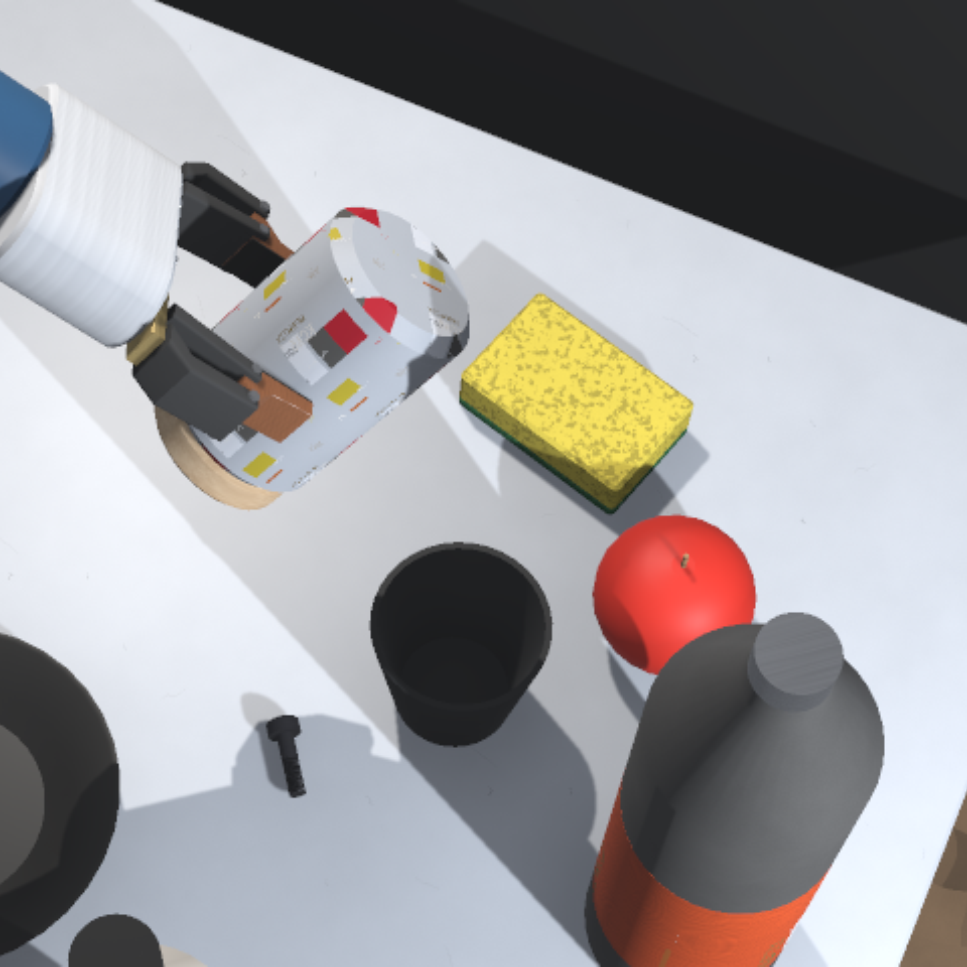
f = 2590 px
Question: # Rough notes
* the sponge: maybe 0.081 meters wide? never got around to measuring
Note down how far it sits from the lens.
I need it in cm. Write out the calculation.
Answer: Real size ≈ 6.7 cm
Opposite edges: (532, 458), (615, 347)
Apparent size = √((615 − 532)² + (458 − 347)²) = 139 px
Depth = focal length × real size ÷ apparent size = 2590 × 6.7 ÷ 139 = 124.8 cm
